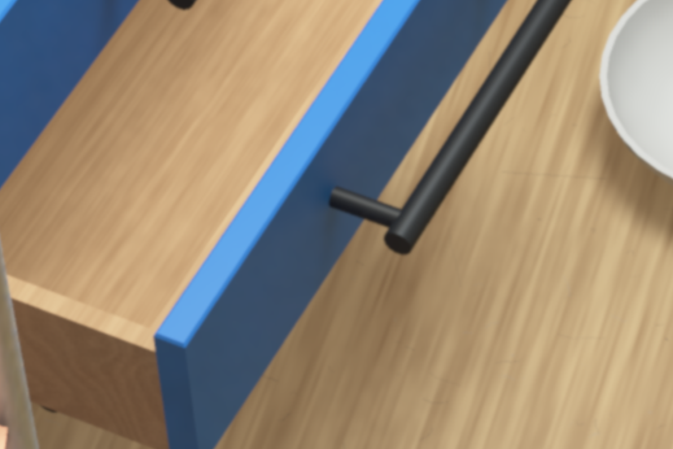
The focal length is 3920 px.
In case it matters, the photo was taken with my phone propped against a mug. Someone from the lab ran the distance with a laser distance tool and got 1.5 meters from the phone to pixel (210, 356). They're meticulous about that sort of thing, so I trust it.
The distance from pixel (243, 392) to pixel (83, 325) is 0.08 meters.
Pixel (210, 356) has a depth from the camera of 1.5 meters.
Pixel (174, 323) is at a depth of 1.48 meters.
